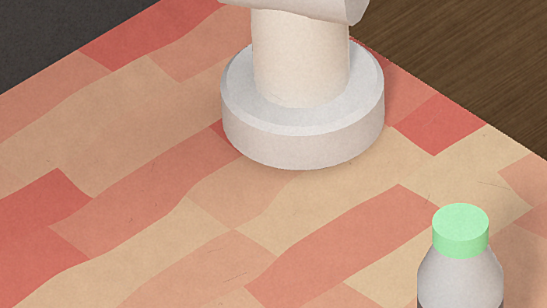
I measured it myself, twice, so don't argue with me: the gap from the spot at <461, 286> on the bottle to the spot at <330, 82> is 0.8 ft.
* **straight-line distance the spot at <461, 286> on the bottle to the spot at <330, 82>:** 0.8 ft.
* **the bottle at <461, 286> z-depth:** 5.6 ft.
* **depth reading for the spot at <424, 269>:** 5.6 ft.
